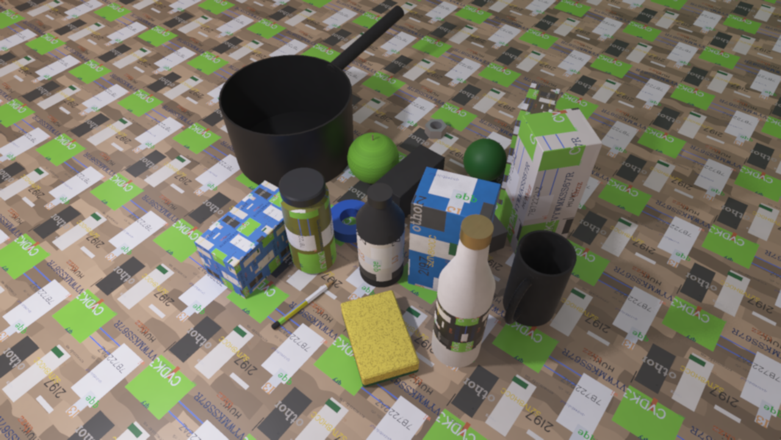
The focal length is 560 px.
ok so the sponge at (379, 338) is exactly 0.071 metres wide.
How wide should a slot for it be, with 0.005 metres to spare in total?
That would be 0.076 metres.
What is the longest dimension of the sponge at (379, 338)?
It's 0.11 metres long.
